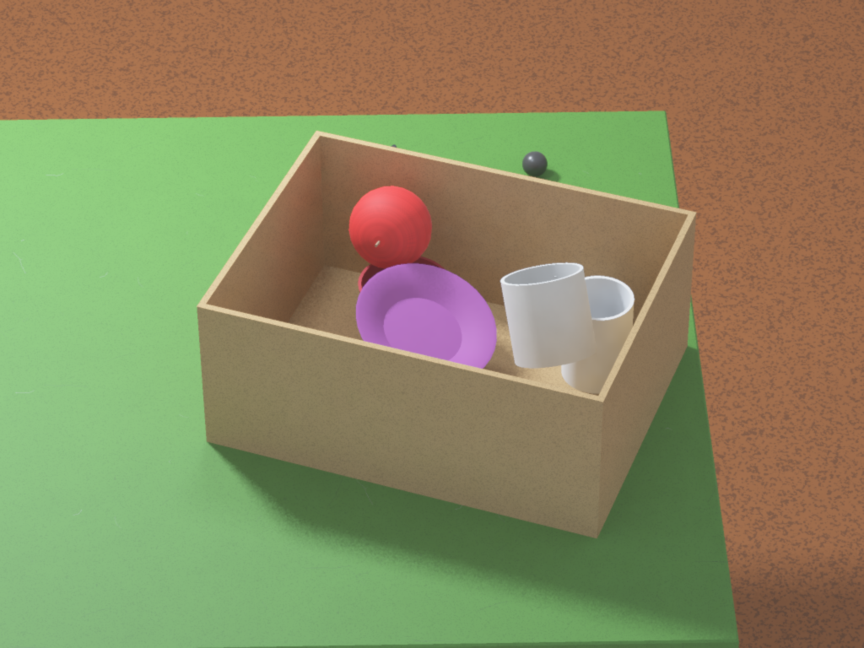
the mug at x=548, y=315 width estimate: 0.08 m
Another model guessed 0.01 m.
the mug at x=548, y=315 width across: 0.08 m
